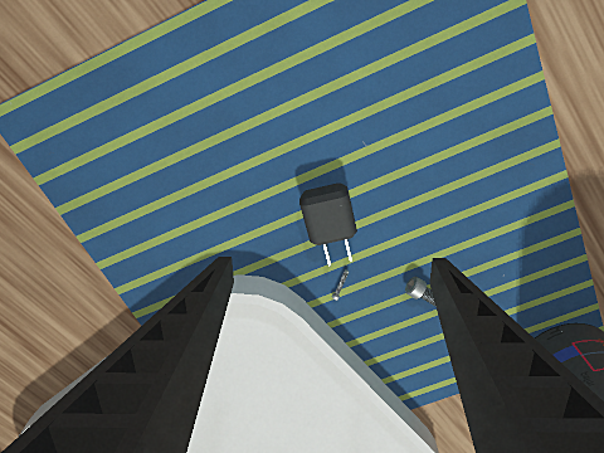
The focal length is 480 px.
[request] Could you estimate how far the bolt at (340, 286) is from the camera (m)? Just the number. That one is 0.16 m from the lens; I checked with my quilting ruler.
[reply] 0.16
